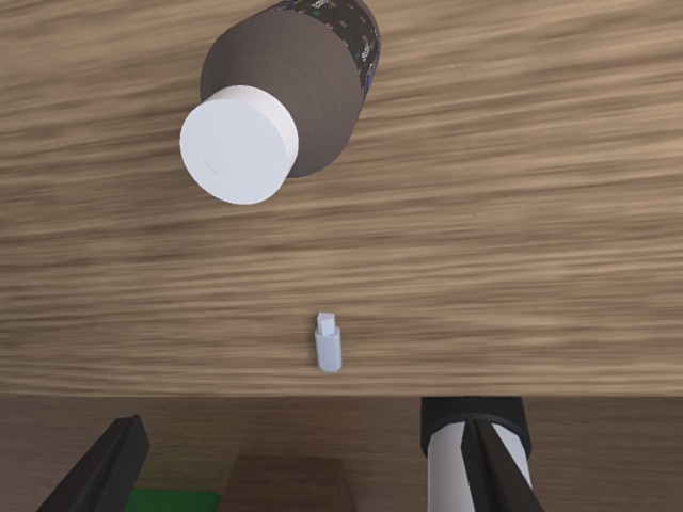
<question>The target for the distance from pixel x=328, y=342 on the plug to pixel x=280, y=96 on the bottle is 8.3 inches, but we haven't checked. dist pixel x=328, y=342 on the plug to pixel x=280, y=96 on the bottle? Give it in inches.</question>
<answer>9.8</answer>
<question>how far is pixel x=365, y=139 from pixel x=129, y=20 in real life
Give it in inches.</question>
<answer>5.7</answer>
